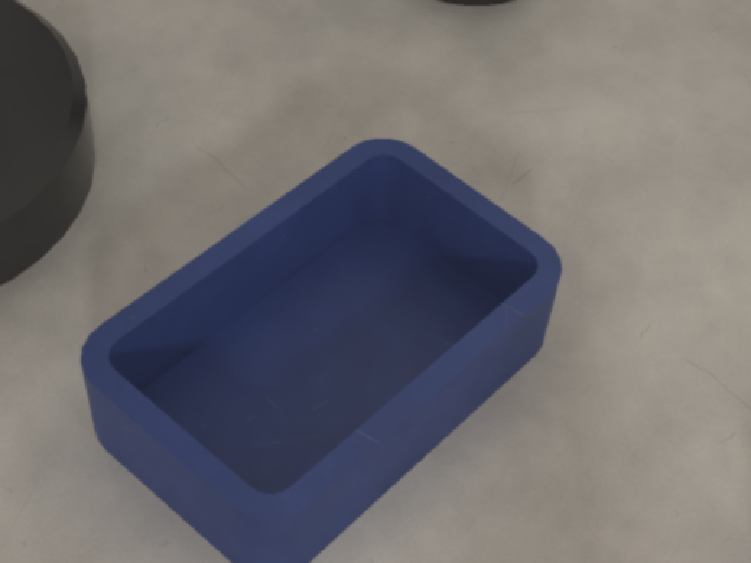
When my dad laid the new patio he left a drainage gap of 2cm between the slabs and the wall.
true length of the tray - 14cm
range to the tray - 43cm
